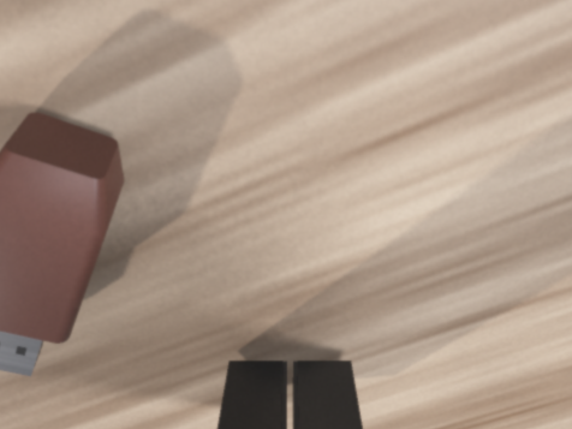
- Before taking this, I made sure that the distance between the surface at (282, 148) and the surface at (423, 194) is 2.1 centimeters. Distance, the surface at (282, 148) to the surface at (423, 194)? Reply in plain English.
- 2.1 centimeters
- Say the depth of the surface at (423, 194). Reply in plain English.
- That's 7.2 centimeters.
